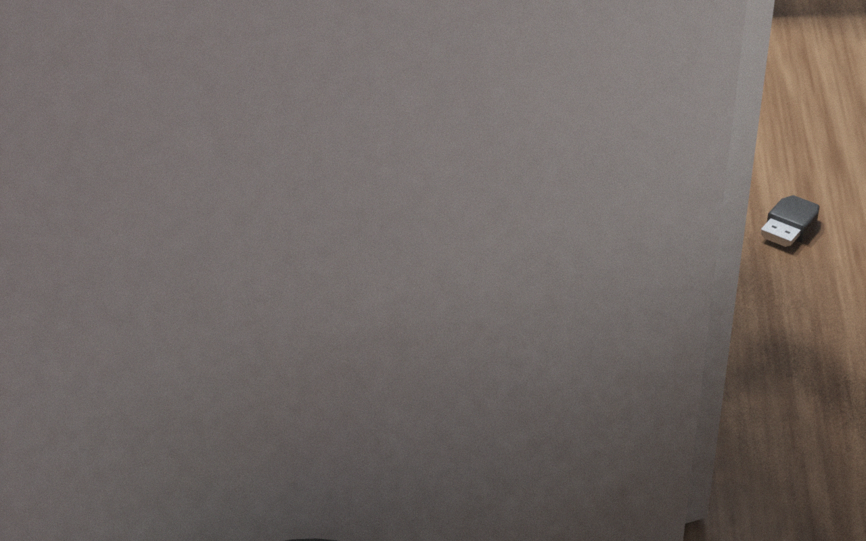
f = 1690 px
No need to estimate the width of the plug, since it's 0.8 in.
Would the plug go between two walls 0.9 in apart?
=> yep
